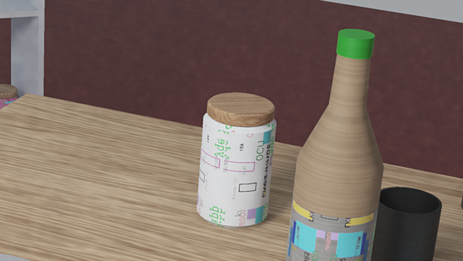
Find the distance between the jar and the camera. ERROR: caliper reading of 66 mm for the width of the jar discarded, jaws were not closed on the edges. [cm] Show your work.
Actual size ~ 8.0 cm
Opposite edges: (200, 158), (272, 163)
Size in the image = sqrt((272 - 200)**2 + (163 - 158)**2) = 72 px
Focal length ~ 1150 px
Depth = focal length * actual size / size in the image = 1150 * 8.0 / 72 = 127.8 cm
